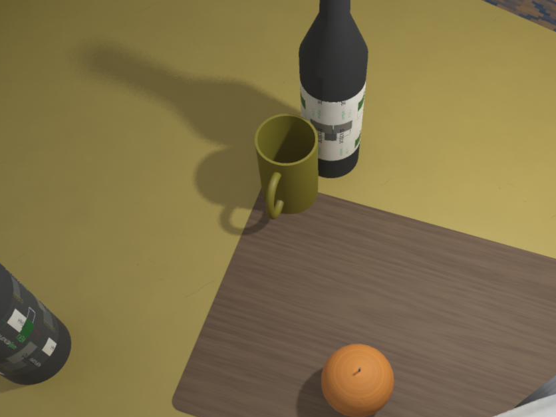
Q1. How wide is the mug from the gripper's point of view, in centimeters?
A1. 7 cm

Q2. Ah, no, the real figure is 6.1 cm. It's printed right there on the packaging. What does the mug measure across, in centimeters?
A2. 6.1 cm

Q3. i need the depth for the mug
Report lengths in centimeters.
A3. 65 cm

